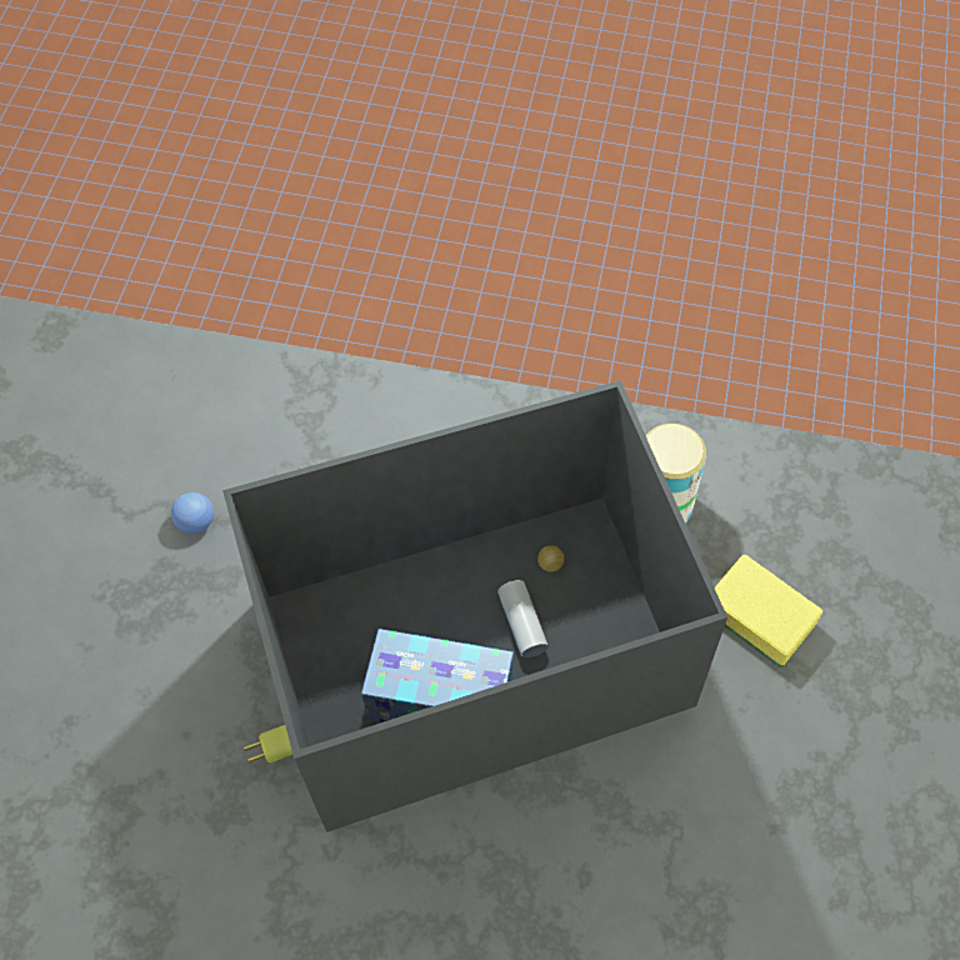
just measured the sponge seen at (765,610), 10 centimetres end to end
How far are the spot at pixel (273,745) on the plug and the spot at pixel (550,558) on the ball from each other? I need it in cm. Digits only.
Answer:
32
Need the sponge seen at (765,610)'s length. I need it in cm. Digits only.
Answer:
10
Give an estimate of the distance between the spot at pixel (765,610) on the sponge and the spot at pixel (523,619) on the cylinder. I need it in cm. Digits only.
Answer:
24
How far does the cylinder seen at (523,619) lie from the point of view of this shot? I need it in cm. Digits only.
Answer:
130
